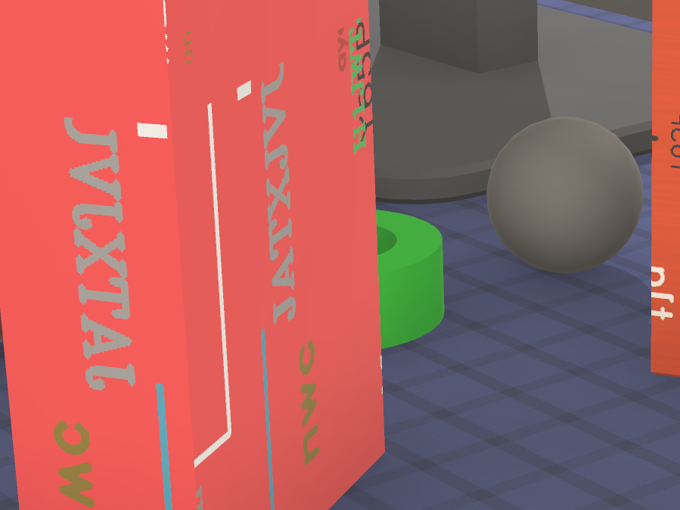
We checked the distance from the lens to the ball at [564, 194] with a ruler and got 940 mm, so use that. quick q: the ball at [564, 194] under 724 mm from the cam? no
